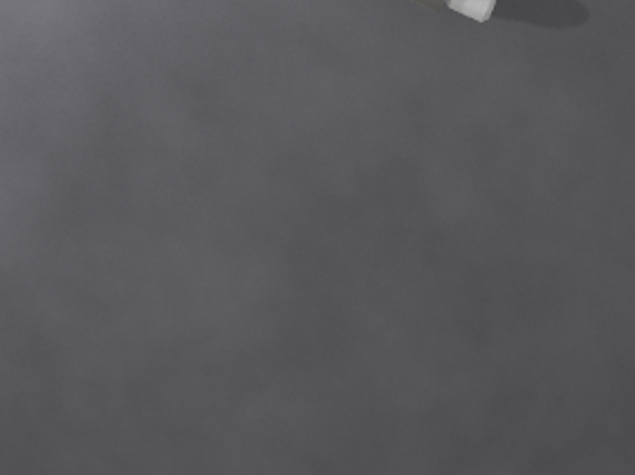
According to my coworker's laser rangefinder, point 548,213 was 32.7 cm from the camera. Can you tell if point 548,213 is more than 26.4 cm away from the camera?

yes

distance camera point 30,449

approximately 38.9 cm

